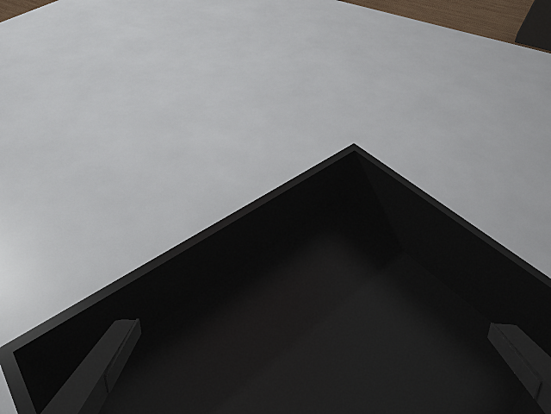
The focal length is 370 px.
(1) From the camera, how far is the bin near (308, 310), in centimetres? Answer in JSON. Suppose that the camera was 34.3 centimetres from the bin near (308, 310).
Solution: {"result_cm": 34.3}
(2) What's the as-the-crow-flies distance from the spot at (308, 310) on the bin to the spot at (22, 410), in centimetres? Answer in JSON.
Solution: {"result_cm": 21.8}
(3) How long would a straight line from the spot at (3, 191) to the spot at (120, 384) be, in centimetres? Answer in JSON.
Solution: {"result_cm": 28}
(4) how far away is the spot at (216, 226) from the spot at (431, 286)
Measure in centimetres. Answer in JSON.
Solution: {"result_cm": 21.8}
